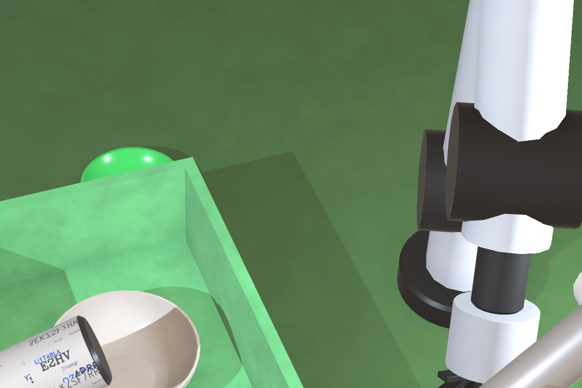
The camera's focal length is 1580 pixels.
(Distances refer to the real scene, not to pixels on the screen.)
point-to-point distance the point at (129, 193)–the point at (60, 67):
1.2 feet
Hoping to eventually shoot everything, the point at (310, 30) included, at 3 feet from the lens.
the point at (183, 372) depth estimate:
5.4 feet
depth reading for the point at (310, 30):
6.9 feet
